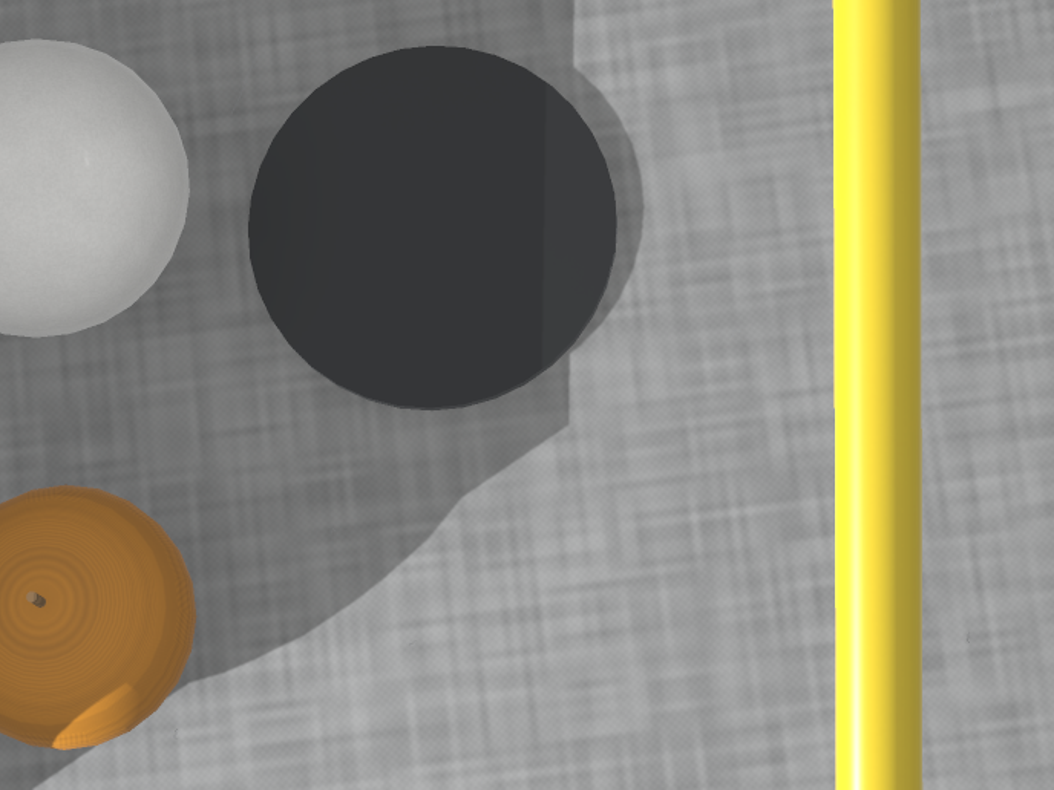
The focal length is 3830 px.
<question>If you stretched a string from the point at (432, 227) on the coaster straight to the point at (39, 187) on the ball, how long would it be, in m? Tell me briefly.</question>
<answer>Roughly 0.109 meters.</answer>
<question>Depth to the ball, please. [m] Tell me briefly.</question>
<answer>0.9 meters.</answer>
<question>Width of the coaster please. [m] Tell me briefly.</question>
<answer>roughly 0.092 meters</answer>
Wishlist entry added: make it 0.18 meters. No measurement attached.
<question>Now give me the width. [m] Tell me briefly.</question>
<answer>0.092 meters</answer>
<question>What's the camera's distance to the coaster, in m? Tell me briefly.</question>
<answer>Somewhere near 0.959 meters.</answer>
